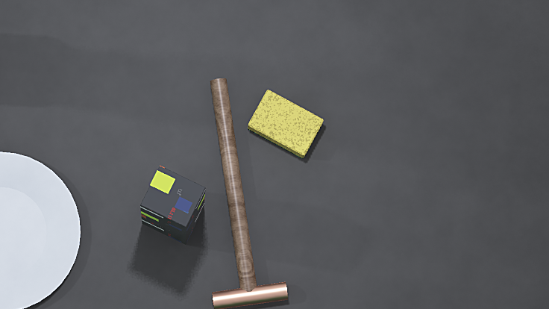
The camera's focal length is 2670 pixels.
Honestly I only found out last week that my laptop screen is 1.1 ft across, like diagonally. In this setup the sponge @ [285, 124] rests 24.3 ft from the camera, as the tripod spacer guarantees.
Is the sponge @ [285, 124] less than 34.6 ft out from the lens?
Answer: Yes
